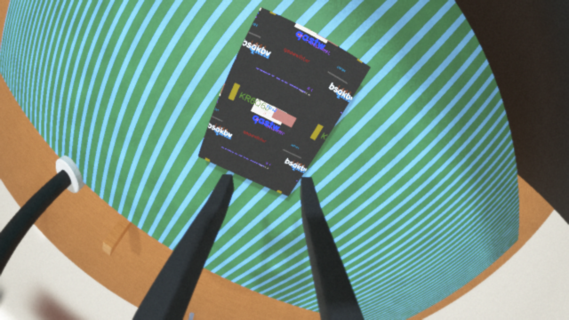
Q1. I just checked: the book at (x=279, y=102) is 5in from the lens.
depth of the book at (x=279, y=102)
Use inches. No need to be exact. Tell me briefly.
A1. The stated value is 5in.

